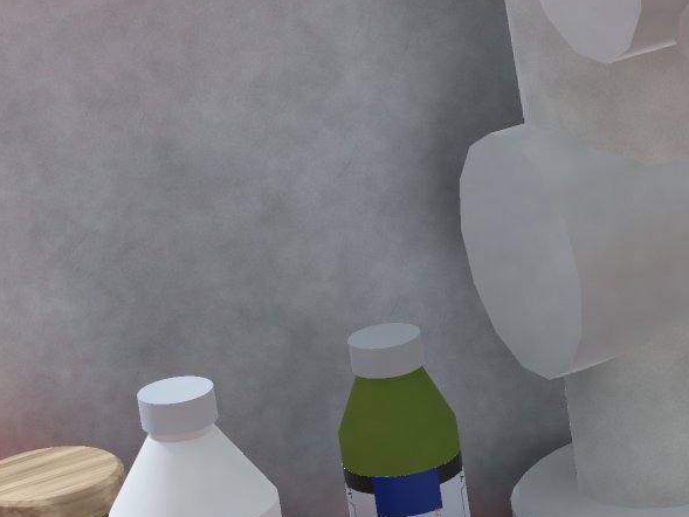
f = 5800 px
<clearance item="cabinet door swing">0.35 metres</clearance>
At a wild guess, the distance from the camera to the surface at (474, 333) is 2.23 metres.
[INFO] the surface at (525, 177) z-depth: 2.36 metres
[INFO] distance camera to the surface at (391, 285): 2.45 metres
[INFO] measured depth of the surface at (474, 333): 2.47 metres
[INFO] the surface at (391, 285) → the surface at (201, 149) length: 0.11 metres
